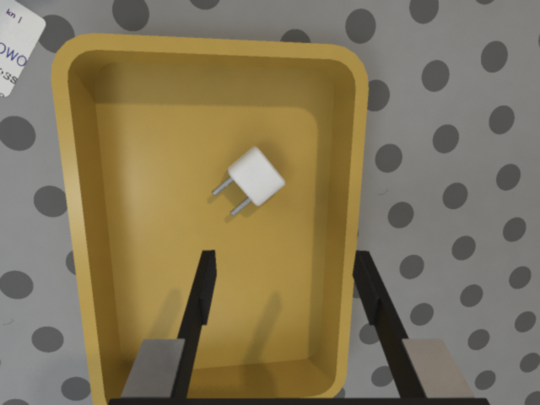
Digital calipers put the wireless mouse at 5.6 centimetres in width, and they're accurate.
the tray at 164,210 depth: 24.2 centimetres
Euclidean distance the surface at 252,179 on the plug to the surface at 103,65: 11.7 centimetres
